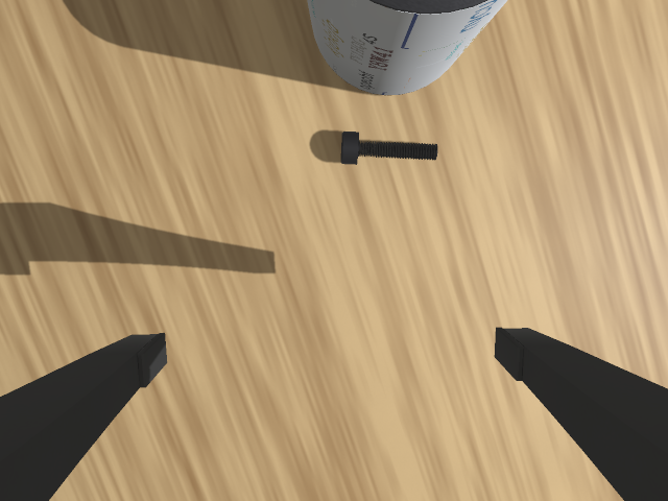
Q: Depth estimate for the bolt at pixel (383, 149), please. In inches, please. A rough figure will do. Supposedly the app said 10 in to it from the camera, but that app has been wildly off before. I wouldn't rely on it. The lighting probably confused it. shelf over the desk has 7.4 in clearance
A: 8
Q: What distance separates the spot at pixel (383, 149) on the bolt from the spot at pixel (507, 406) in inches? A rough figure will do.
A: 6
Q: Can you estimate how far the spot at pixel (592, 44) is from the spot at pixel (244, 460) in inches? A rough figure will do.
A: 11
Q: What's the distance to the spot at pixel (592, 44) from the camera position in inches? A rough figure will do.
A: 9
